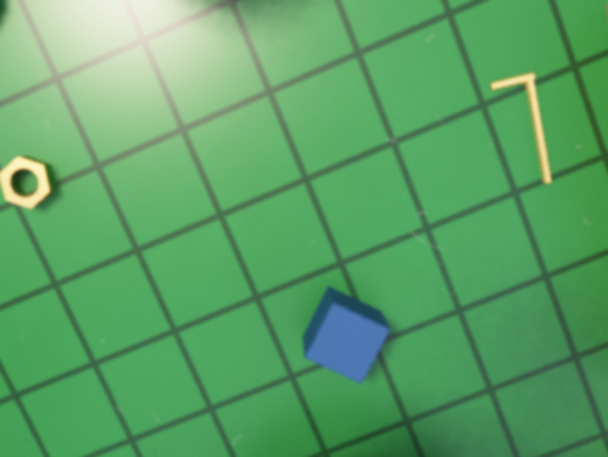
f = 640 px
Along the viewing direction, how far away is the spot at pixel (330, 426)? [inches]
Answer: 11.9
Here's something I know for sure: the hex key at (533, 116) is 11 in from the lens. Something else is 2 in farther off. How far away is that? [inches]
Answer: 13
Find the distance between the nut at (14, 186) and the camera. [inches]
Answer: 10.7
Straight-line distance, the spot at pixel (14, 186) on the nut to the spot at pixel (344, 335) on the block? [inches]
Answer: 6.1
